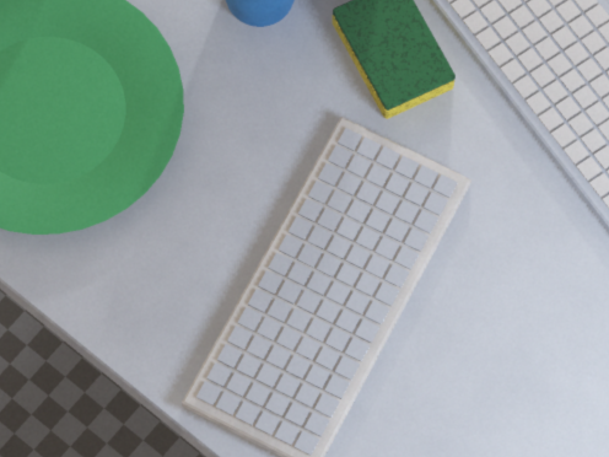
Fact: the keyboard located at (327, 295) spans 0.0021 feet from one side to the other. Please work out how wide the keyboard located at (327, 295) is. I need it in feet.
0.0021 feet can't be right. It looks like about 0.4 feet.
